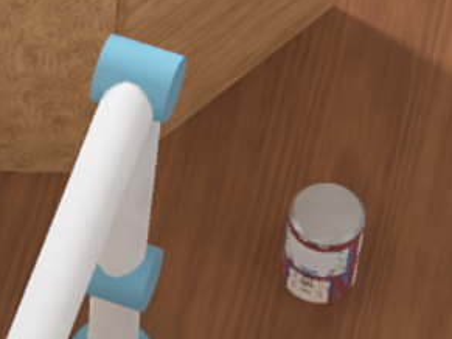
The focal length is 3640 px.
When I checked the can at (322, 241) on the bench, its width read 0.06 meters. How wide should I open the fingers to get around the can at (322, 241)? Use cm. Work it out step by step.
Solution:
Actual size: about 6.0 cm (from the question)
There's nothing to calculate: the width is 6.0 cm.
